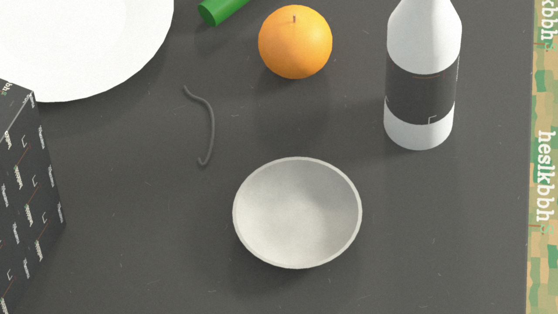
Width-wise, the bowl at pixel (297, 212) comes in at 0.4 feet.
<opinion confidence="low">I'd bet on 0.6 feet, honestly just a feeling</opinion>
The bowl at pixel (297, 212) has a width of 0.4 feet.
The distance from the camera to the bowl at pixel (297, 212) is 5.1 feet.
